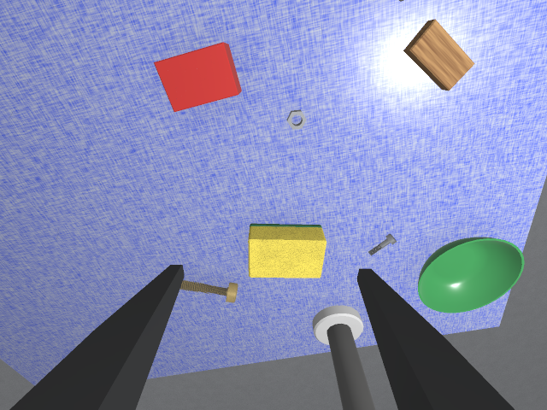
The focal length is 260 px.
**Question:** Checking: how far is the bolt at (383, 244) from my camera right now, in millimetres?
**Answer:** 386 millimetres

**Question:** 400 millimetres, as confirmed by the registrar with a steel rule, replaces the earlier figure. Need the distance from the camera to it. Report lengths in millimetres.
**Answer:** 400 millimetres

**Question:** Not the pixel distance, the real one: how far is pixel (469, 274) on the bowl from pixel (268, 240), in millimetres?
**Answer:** 357 millimetres

